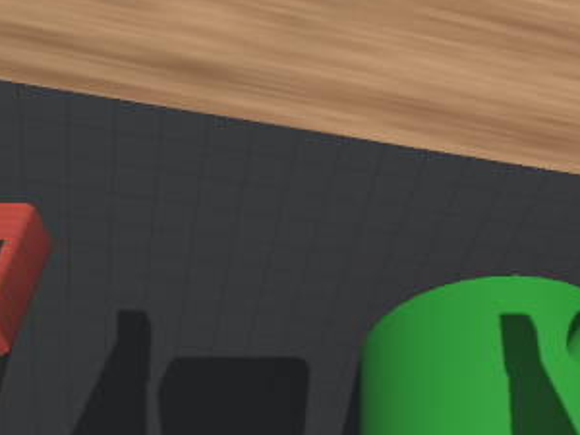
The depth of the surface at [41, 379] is 29.4 cm.
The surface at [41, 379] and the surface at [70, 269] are 6.2 cm apart.
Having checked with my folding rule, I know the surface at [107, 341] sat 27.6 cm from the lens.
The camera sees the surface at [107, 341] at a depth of 27.6 cm.
